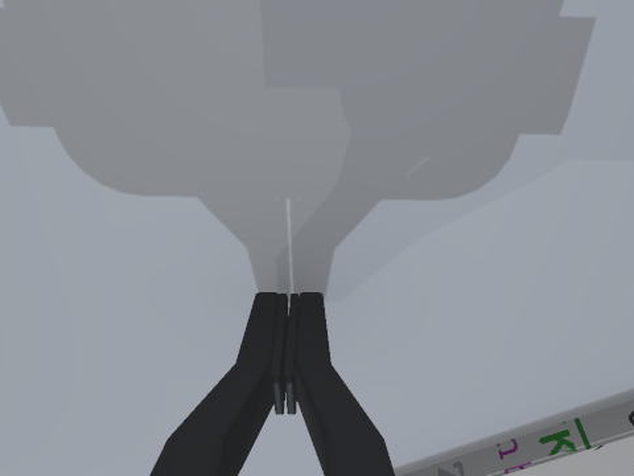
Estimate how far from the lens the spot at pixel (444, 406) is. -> 0.162 m
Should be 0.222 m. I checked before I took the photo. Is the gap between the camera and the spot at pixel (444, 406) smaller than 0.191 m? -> no
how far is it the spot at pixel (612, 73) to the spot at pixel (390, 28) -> 0.06 m
